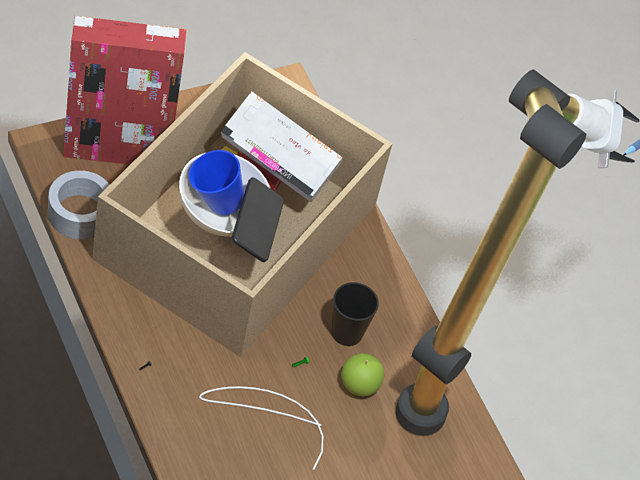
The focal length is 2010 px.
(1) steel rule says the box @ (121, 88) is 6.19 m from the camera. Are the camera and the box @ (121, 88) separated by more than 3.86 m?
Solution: yes
